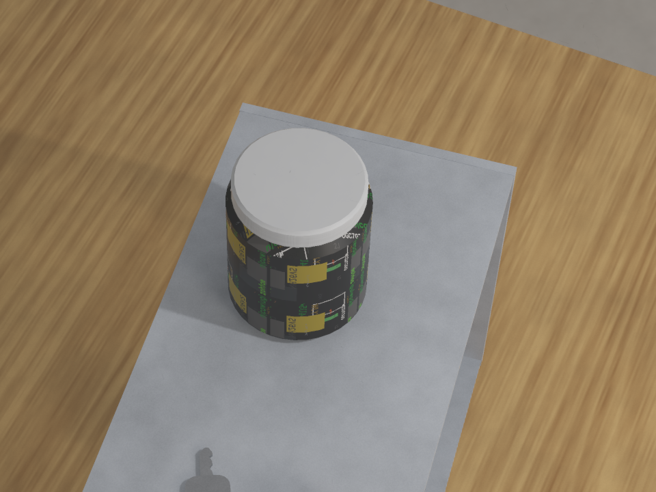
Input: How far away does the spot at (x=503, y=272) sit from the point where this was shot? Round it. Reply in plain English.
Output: Along the camera's viewing axis, the spot at (x=503, y=272) is 142 centimetres out.
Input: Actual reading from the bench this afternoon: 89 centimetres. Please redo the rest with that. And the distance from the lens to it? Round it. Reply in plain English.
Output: The spot at (x=503, y=272) sits 89 centimetres from the camera.
